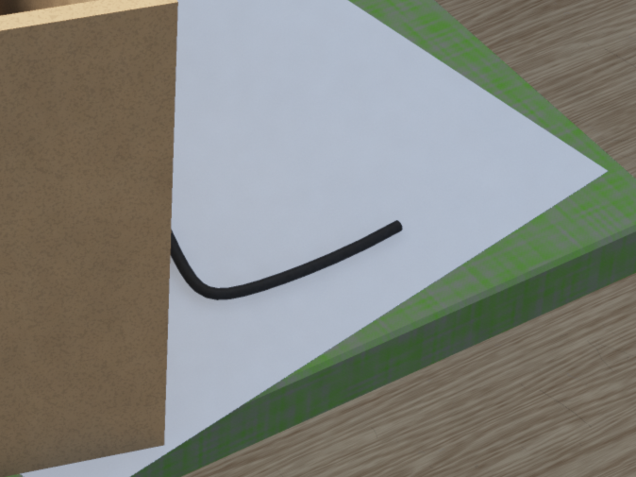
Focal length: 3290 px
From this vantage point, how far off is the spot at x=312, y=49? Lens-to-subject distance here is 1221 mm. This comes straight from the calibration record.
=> 1221 mm
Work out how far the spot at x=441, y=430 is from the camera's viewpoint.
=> 2098 mm
